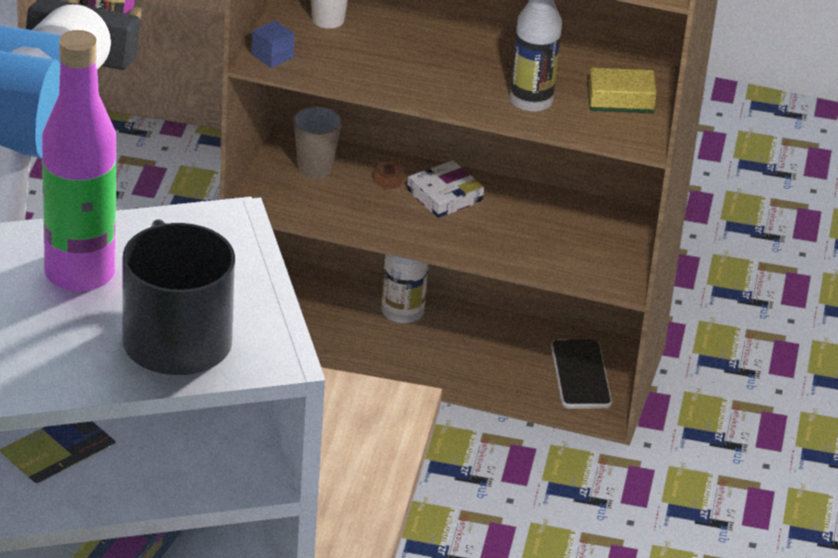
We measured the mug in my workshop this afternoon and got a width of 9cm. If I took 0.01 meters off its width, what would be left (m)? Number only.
0.08

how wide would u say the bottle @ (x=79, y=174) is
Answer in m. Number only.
0.06

